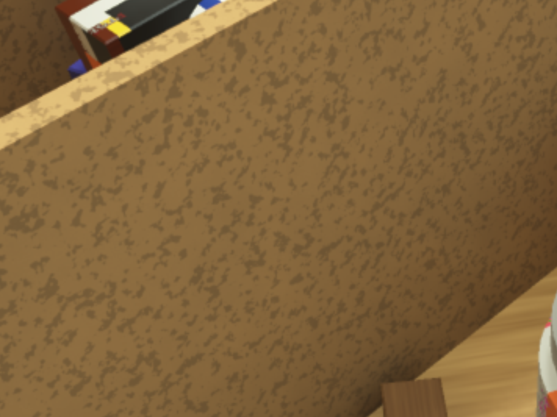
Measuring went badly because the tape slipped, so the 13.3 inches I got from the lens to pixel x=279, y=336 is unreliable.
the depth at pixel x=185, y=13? about 16.5 inches
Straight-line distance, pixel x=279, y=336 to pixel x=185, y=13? about 5 inches
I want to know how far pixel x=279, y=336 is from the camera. about 16.3 inches
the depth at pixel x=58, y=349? about 13.5 inches
